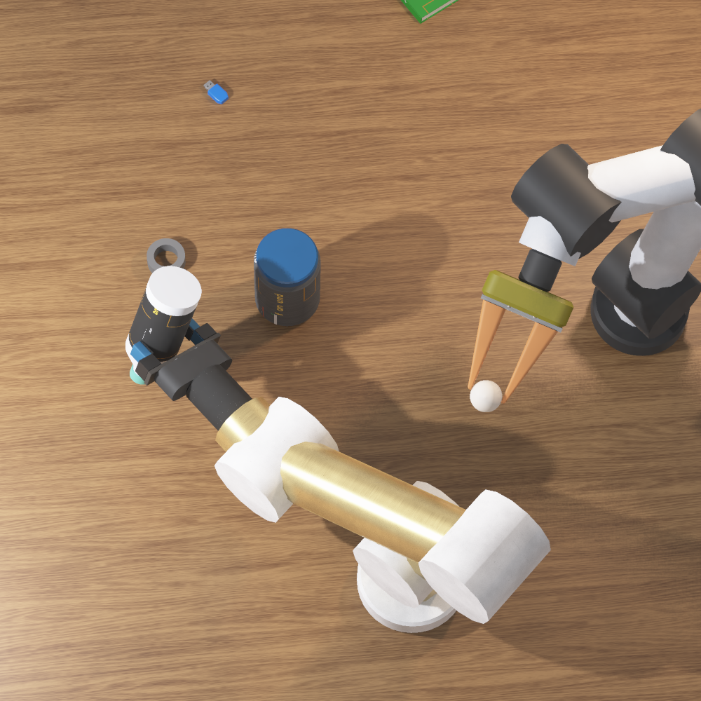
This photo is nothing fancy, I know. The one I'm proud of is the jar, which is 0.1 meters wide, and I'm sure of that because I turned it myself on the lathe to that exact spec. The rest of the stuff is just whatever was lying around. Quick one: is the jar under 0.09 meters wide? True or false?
False.
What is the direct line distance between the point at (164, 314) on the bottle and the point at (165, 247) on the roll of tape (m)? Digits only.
0.35
